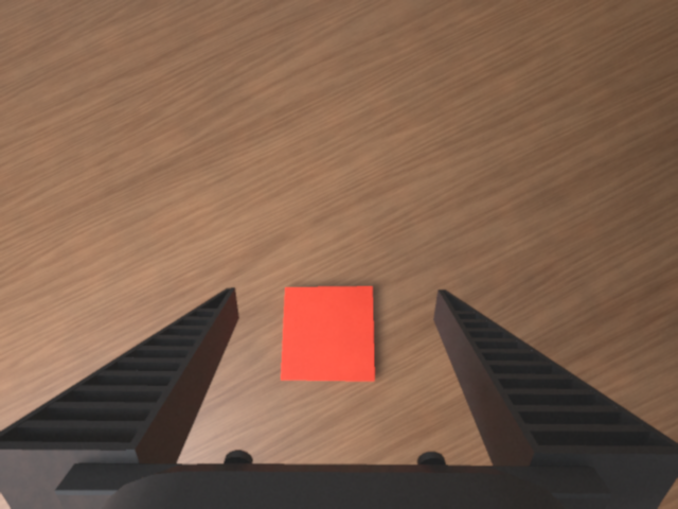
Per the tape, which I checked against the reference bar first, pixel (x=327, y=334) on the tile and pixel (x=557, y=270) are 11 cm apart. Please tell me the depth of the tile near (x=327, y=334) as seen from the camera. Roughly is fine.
About 15 cm.

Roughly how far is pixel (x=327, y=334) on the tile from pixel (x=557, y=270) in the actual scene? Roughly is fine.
11 cm.

